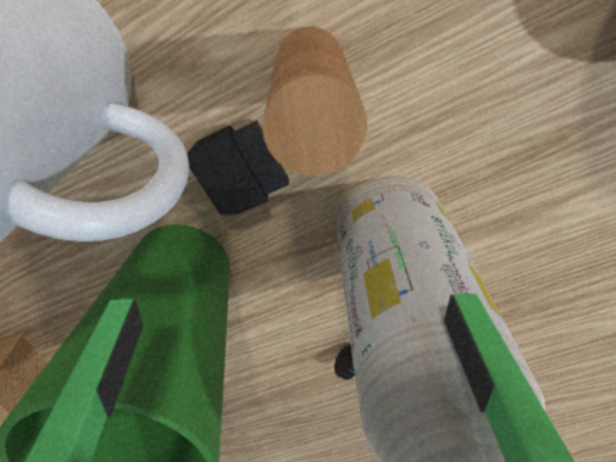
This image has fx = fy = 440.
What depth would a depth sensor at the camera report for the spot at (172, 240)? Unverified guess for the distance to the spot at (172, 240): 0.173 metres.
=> 0.202 metres
